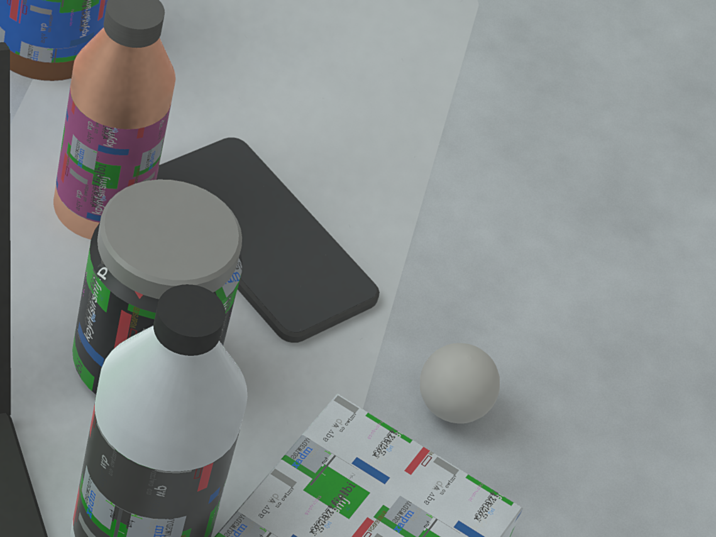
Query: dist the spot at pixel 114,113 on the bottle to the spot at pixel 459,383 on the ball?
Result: ~22.8 centimetres.
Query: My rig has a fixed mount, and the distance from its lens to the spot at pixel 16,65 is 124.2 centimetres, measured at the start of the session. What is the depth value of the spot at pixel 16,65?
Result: 124.2 centimetres.
